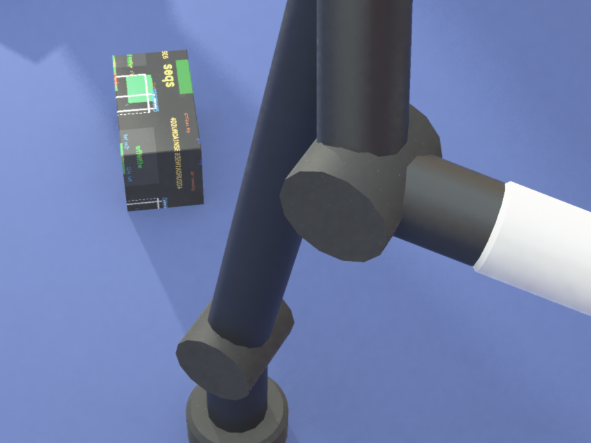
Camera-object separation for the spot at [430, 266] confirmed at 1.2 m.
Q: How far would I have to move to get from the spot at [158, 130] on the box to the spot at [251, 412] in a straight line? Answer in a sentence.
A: Between the spot at [158, 130] on the box and the spot at [251, 412], the distance is 0.311 m.
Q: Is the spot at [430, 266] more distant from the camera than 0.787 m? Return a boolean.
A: true
